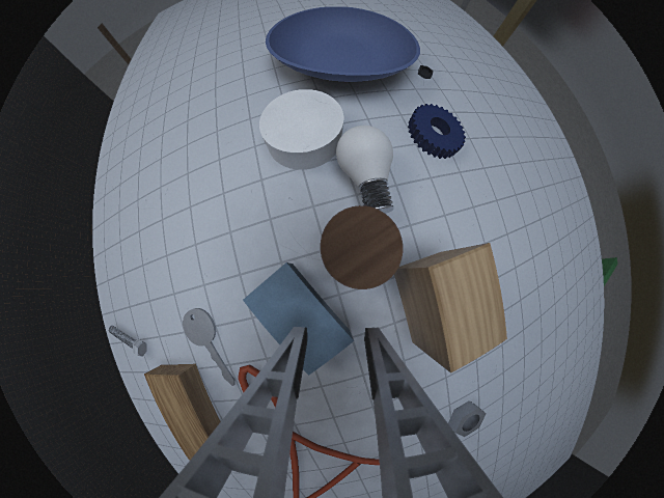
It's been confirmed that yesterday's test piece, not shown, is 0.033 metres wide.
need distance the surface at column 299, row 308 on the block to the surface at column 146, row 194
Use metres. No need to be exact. A string stretched from the surface at column 299, row 308 on the block to the surface at column 146, row 194 would measure 0.16 metres.
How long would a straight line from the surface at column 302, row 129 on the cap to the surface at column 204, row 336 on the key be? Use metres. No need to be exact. Taking depth into account, the surface at column 302, row 129 on the cap and the surface at column 204, row 336 on the key are 0.14 metres apart.
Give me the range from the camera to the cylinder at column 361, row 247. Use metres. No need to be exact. The cylinder at column 361, row 247 has a depth from the camera of 0.1 metres.
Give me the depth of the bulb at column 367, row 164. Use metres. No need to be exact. The range from the camera to the bulb at column 367, row 164 is 0.11 metres.
